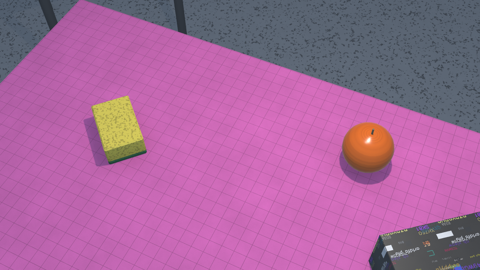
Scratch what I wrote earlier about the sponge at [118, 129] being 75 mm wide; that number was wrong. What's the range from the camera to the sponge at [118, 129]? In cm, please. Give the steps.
Physical size ≈ 5.6 cm
Endpoints: (99, 135), (137, 123)
Size in the image = sqrt((137 - 99)^2 + (135 - 123)^2) = 40 px
Focal length ≈ 560 px
Distance from the camera = focal length * physical size / size in the image = 560 * 5.6 / 40 = 78.4 cm
